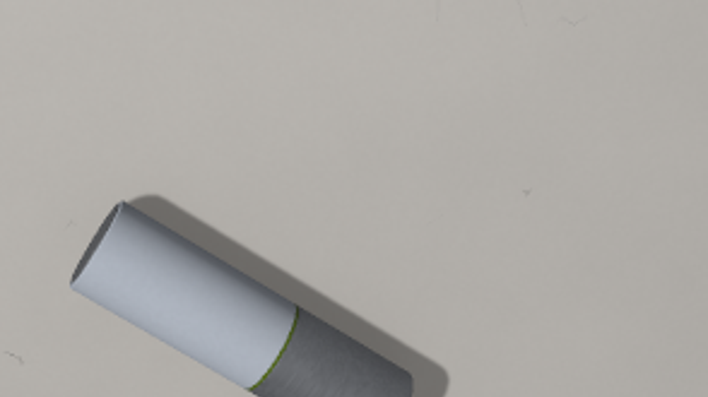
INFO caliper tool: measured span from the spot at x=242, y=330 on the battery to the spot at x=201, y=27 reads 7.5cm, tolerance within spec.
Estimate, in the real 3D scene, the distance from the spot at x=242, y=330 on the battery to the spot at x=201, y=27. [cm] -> 7.5 cm, going by the figure you gave.
